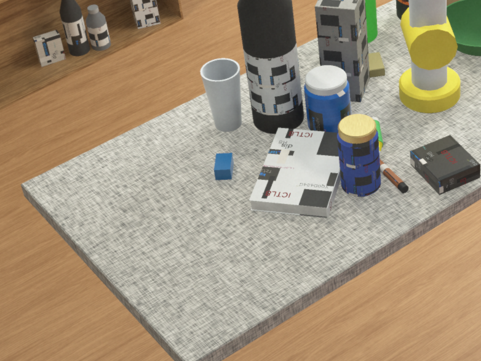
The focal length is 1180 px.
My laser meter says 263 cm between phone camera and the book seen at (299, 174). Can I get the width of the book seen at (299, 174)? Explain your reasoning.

Depth ≈ 263.0 cm (as stated)
Endpoints: (262, 168), (340, 176)
Apparent span = √((340 − 262)² + (176 − 168)²) = 78 px
Real span = depth × apparent span ÷ focal length = 263.0 × 78 ÷ 1180 = 17.4 cm
